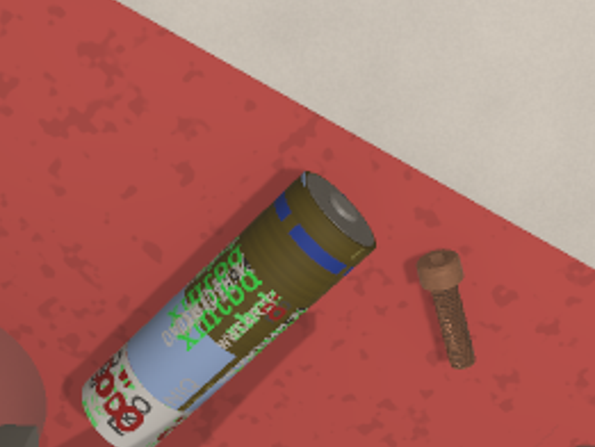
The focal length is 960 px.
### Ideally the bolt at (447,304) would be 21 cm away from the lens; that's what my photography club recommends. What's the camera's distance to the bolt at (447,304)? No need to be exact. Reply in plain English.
The depth of the bolt at (447,304) is 20 cm.

